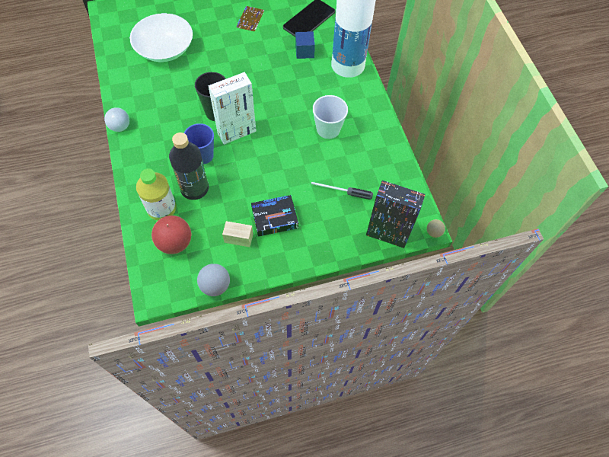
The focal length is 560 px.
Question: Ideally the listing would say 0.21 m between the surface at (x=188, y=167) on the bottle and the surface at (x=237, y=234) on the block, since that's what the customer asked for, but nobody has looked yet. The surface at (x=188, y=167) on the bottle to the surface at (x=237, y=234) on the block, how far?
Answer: about 0.172 m

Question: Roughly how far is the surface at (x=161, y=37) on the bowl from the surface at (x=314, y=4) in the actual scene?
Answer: about 0.429 m

